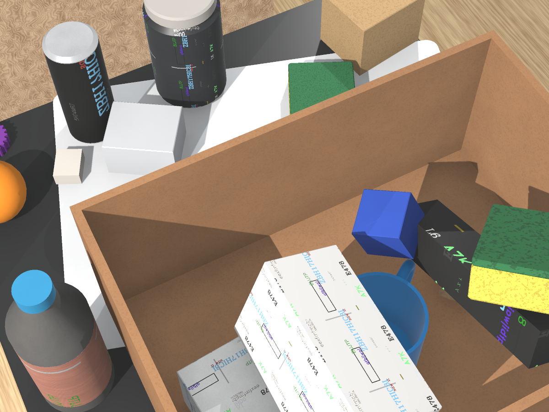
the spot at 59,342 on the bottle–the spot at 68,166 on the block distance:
274 millimetres
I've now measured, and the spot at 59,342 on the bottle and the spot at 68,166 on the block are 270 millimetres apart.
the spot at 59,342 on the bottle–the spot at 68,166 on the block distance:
270 millimetres
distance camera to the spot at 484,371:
808 millimetres
